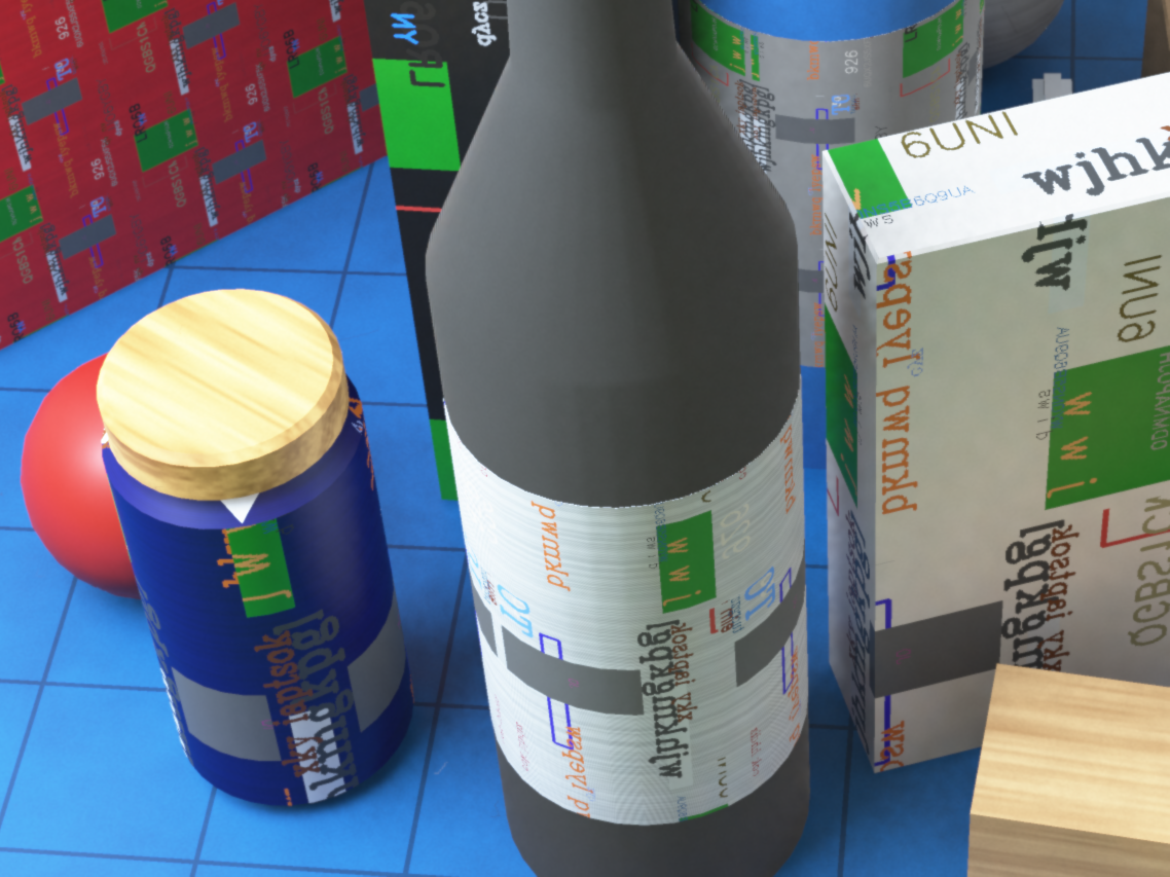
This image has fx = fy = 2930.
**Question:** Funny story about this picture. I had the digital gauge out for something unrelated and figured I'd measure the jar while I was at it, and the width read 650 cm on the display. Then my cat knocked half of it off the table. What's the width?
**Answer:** About 5.9 cm, going by the photo. Is 650 cm a typo?

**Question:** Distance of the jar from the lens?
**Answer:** about 66.1 cm

